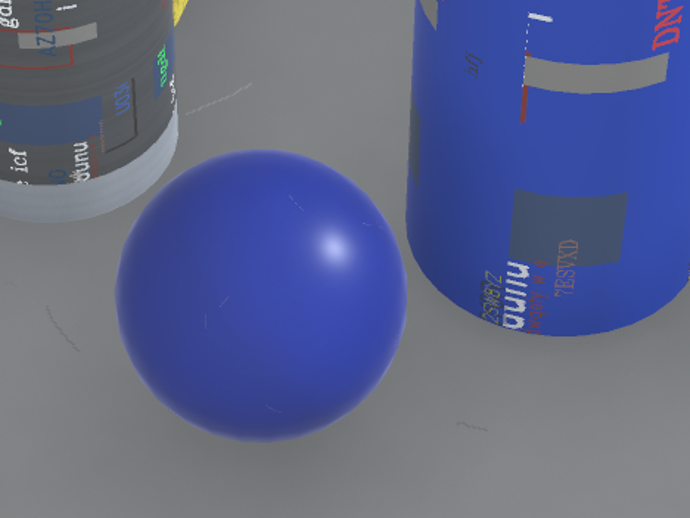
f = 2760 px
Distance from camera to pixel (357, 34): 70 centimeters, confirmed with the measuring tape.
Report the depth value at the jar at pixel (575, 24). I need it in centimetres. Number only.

55.6

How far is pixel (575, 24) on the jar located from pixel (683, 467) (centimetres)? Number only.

11

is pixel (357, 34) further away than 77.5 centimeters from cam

no

